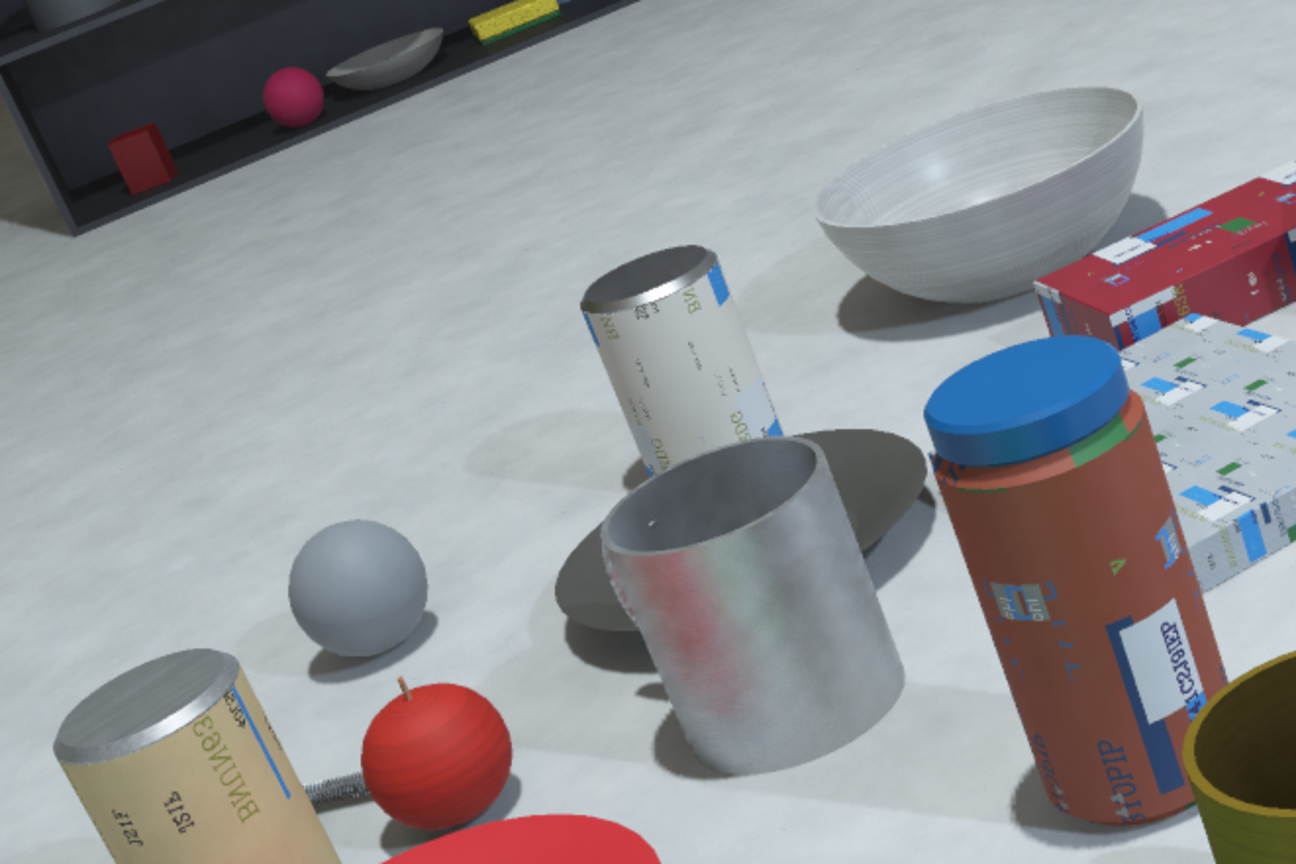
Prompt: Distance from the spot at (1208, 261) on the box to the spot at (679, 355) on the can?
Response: approx. 26.4 centimetres

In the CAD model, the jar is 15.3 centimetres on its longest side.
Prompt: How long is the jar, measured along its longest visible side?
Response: 15.3 centimetres

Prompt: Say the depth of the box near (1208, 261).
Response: approx. 100.3 centimetres

